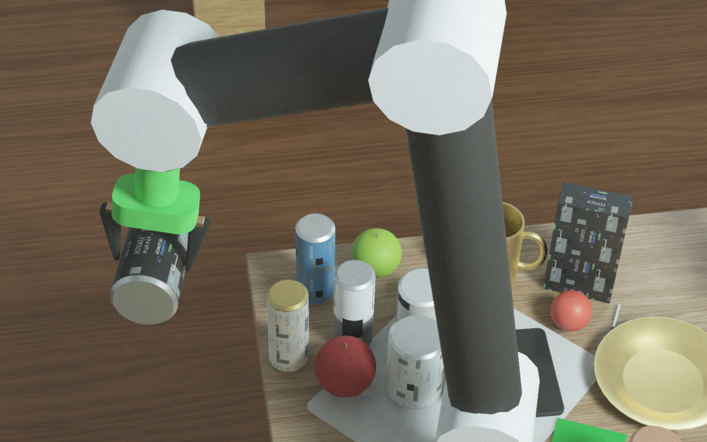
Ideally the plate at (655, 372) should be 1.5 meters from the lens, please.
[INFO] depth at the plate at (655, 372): 2 meters
